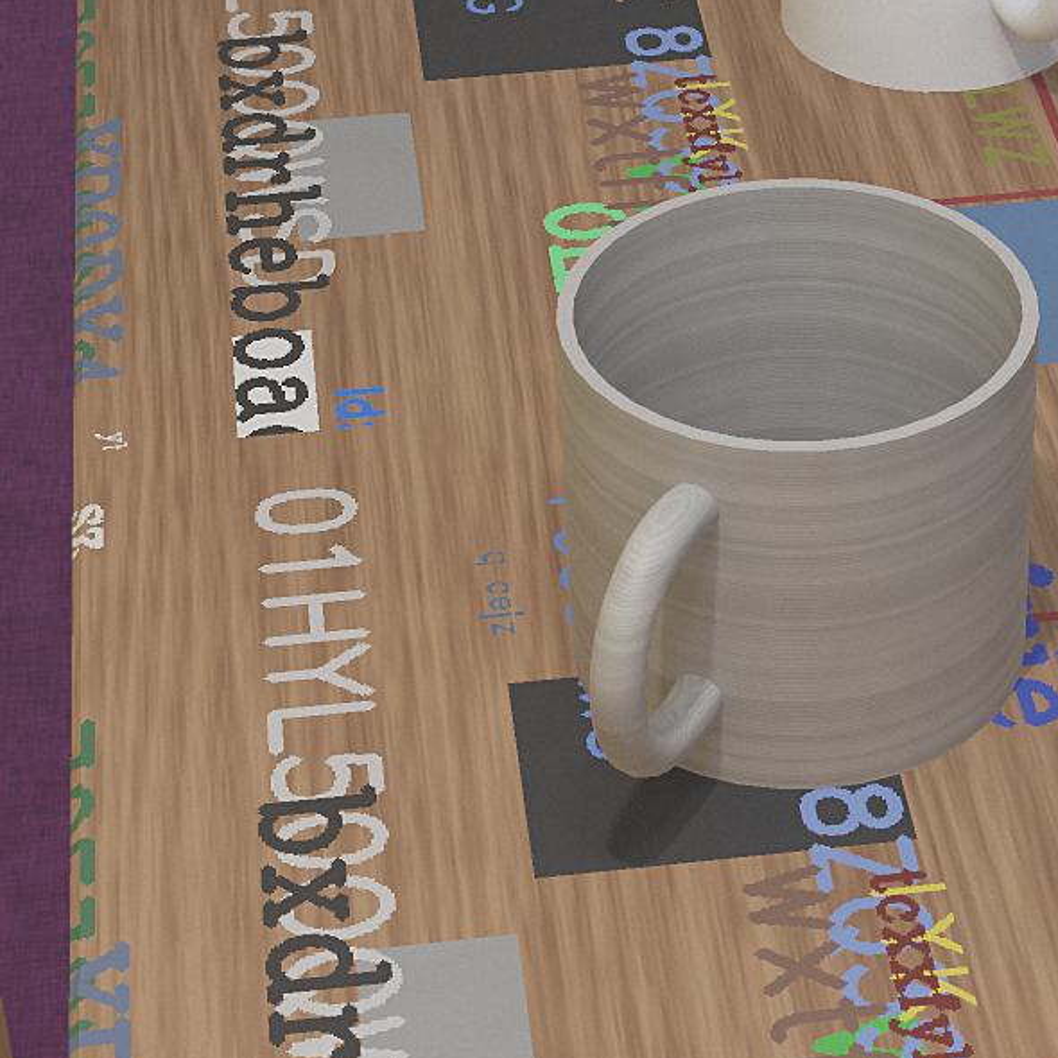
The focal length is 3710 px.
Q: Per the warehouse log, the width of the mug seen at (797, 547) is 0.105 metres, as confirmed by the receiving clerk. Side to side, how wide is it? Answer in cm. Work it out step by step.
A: True size ≈ 10.5 cm (from the question)
Answer: 10.5 cm
